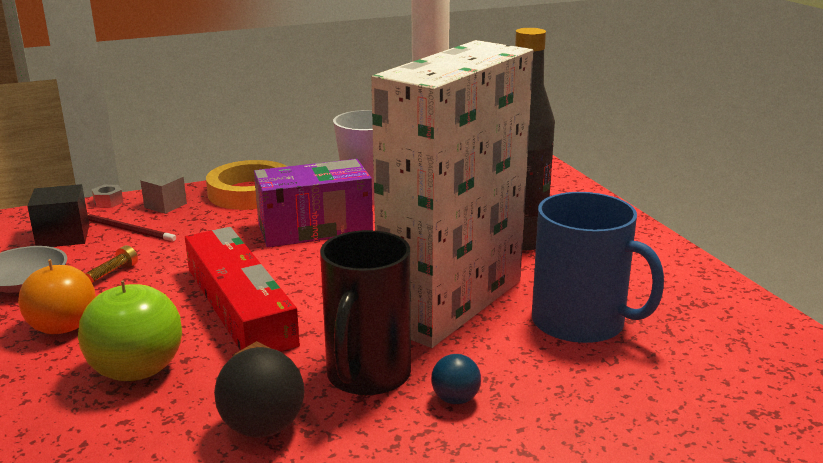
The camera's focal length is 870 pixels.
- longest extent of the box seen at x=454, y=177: 26.3 centimetres.
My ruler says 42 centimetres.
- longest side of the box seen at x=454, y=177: 42 centimetres.
